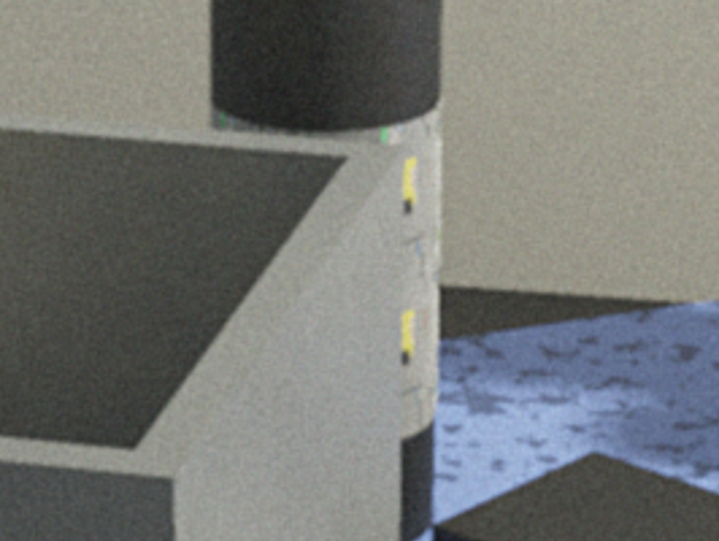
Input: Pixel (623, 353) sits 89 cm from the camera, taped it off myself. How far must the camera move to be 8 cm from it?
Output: 81 cm.
